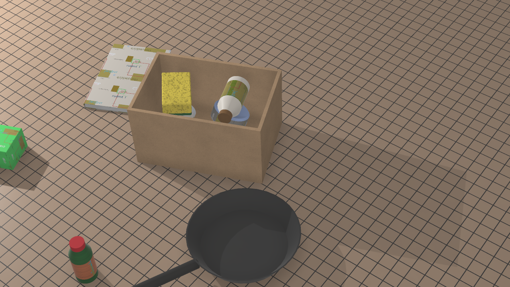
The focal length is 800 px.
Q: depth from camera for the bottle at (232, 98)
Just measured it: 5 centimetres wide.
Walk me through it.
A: True size = 5.0 cm (from the question)
Endpoints: (221, 95), (242, 104)
Apparent size = sqrt((242 - 221)^2 + (104 - 95)^2) = 23 px
Depth = focal length * true size / apparent size = 800 * 5.0 / 23 = 173.9 cm
